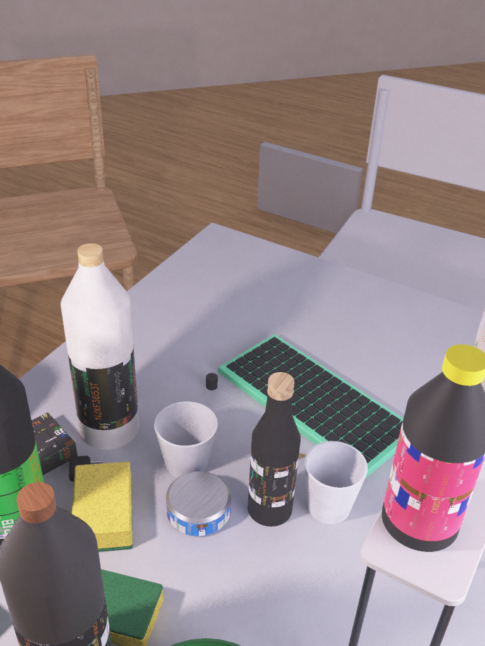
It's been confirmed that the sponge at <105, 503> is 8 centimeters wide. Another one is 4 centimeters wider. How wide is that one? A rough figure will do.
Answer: Going by the figure you gave, it's 12 centimeters.
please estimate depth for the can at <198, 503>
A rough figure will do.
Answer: The depth is 104 centimeters.
